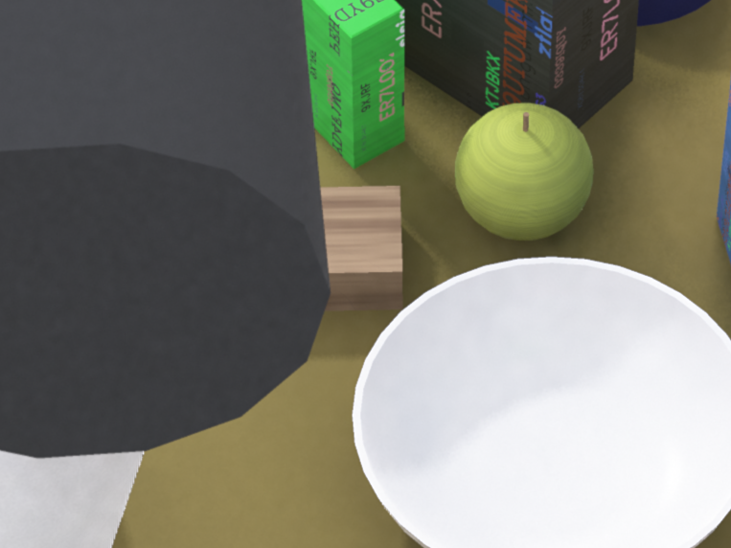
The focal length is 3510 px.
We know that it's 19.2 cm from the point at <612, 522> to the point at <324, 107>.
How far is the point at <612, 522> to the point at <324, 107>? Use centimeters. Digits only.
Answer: 19.2
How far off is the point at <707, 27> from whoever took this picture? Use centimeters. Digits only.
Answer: 127.4
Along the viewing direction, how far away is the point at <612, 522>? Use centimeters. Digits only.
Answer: 113.5
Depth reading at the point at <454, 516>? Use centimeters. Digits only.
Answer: 113.5
